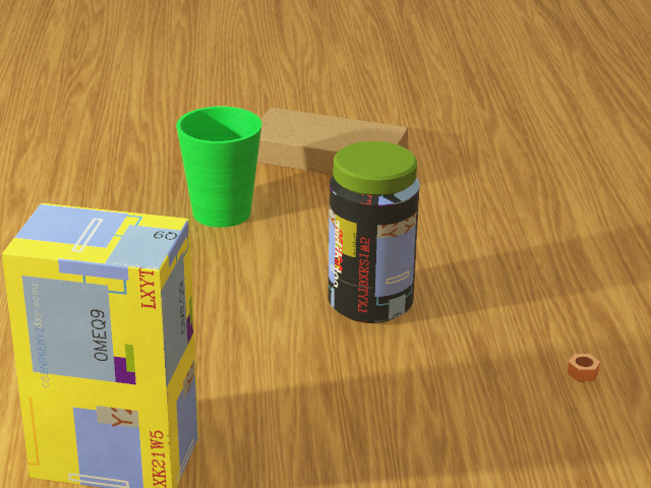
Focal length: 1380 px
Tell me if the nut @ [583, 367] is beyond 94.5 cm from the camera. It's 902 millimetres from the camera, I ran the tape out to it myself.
Nope
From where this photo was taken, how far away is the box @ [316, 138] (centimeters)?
116
